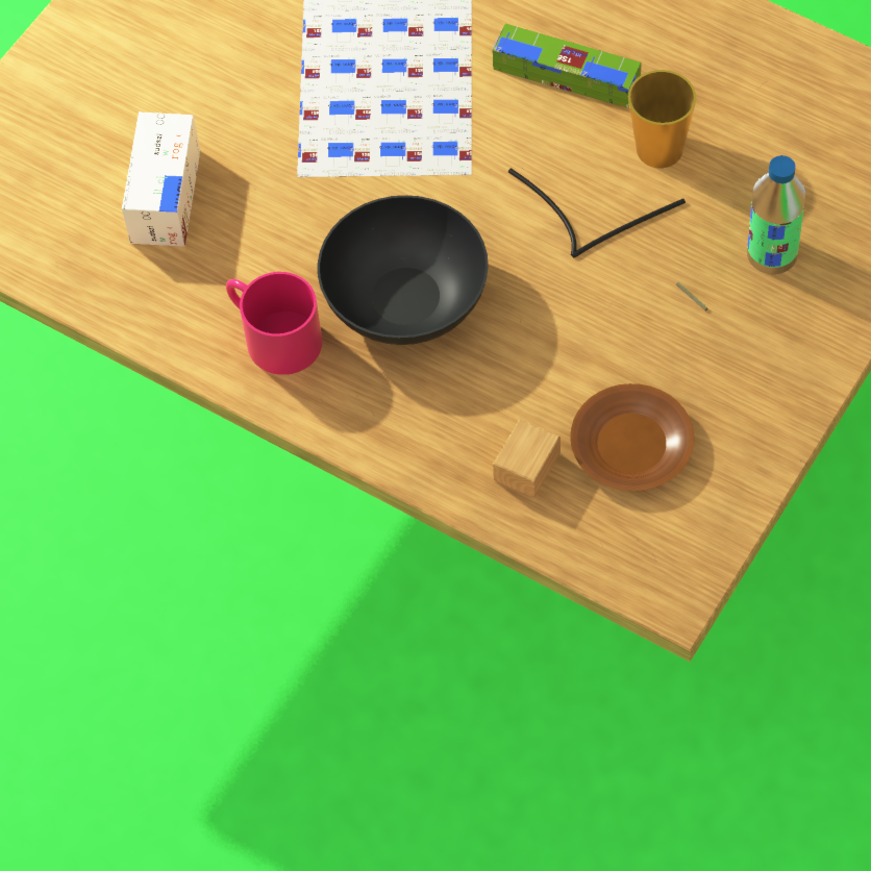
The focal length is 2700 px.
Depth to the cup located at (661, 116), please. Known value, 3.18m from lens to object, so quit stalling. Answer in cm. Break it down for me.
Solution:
Depth = 318.0 cm (as stated)
There's nothing to calculate: the depth is 318.0 cm.
